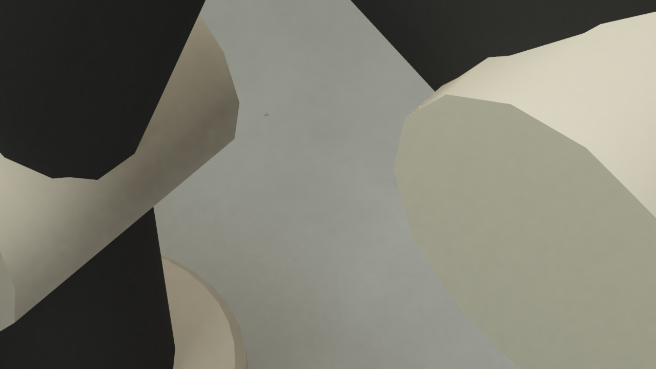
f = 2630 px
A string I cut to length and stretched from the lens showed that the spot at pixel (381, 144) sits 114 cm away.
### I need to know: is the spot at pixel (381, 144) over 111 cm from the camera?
yes

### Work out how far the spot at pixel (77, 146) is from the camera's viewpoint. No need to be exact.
85 cm

